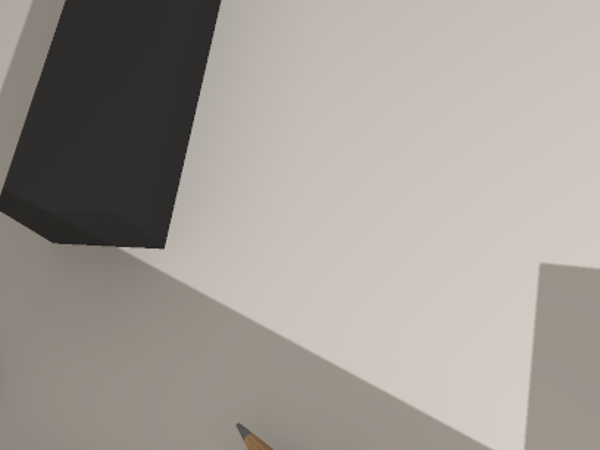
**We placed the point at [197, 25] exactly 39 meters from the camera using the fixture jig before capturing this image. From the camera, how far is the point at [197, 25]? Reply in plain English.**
Roughly 0.215 meters. The 39 meters figure must have the wrong number or unit.

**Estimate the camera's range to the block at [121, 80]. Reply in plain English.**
0.191 meters, roughly.

